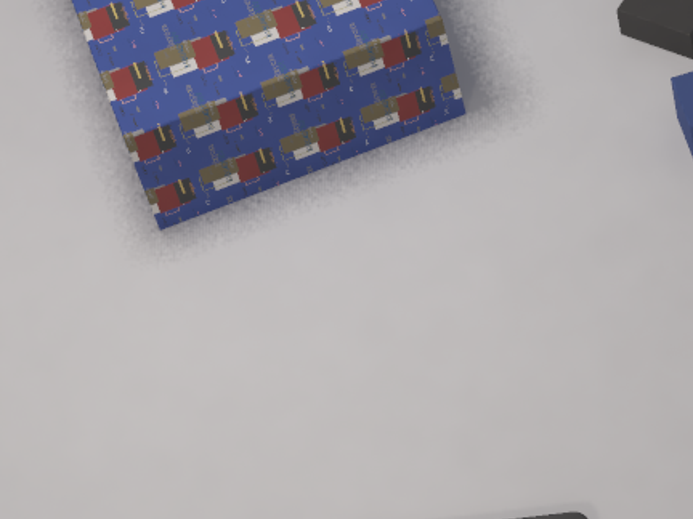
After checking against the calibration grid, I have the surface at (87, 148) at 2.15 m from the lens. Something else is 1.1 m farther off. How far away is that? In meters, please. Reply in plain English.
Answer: That comes to 3.25 m.
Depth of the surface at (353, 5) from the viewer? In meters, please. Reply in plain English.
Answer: Depth: 2.05 m.
